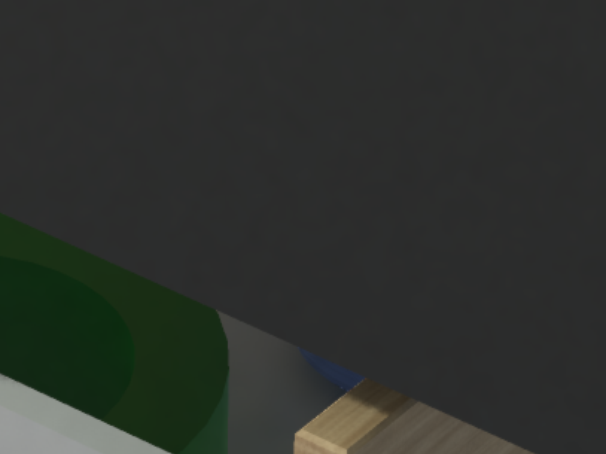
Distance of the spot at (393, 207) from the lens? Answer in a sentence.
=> The spot at (393, 207) has a depth from the camera of 43 inches.
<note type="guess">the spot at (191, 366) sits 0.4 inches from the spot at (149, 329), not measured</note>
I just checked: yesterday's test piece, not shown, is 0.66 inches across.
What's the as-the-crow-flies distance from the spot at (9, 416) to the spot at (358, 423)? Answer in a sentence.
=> The segment joining the spot at (9, 416) and the spot at (358, 423) has a length of 3.2 inches.
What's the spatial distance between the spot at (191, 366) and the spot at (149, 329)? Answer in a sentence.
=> As the crow flies, the spot at (191, 366) to the spot at (149, 329) is 0.6 inches.
